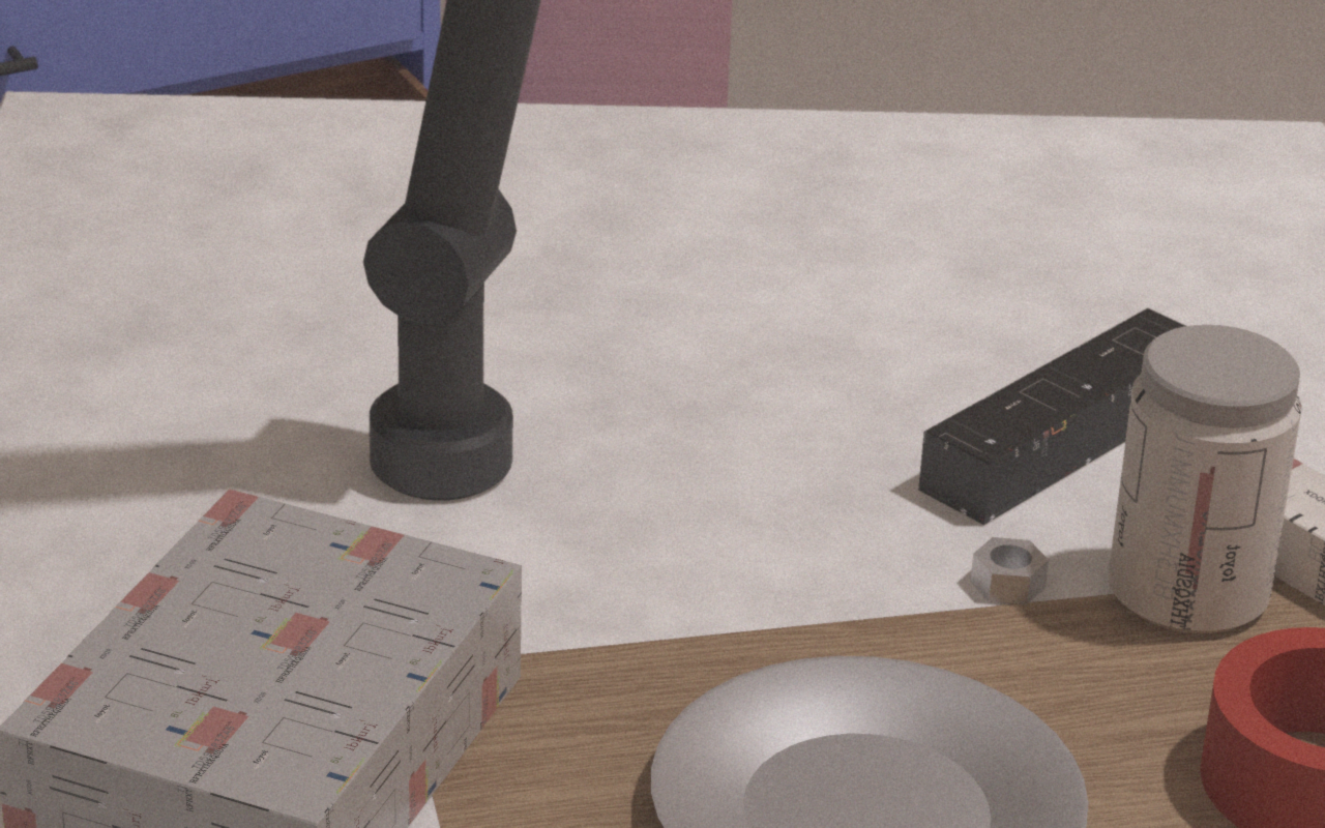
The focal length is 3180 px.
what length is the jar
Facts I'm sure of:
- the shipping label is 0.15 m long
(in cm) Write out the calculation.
Distance: about 152.2 cm
Opposite edges: (1179, 630), (1228, 326)
Size in pixels = sqrt((1228 - 1179)^2 + (630 - 326)^2) = 308 px
Real size = distance * size in pixels / focal length = 152.2 * 308 / 3180 = 14.7 cm
